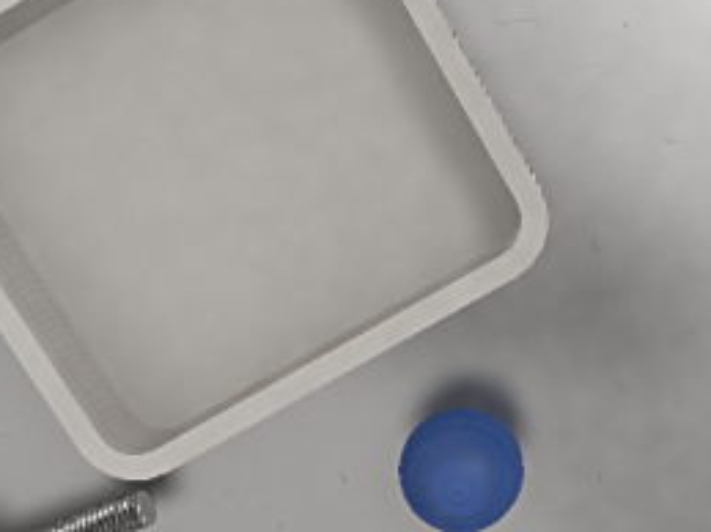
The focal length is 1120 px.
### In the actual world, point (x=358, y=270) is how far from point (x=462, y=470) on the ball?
about 6.1 cm

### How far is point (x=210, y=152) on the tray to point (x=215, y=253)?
about 2.7 cm

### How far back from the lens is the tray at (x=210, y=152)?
about 30.2 cm

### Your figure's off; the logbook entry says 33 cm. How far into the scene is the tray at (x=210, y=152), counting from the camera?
33 cm

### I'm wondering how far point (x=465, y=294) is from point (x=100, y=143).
about 11.4 cm

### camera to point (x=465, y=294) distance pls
about 30.1 cm

